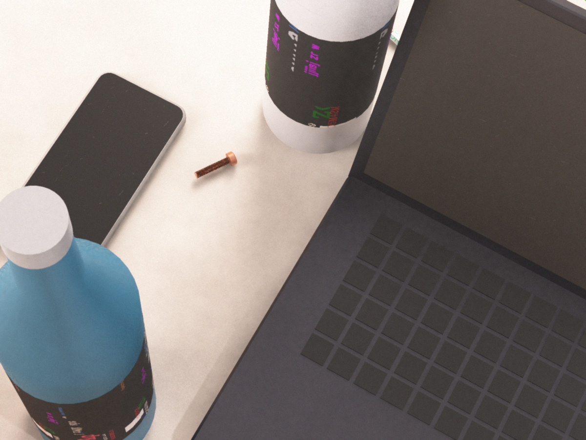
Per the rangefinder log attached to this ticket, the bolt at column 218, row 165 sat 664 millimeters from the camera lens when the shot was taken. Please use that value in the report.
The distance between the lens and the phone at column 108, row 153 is 661 millimeters.
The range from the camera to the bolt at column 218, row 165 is 664 millimeters.
